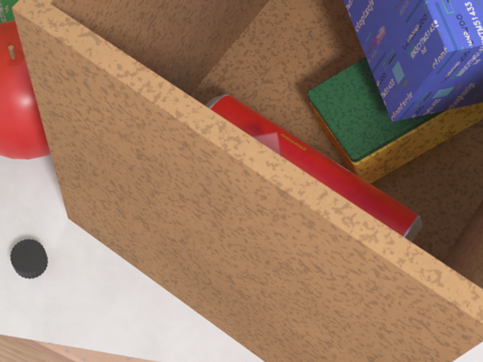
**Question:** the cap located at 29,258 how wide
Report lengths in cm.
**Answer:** 2

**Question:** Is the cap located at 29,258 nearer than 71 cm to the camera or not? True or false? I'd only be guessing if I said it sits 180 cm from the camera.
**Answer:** true

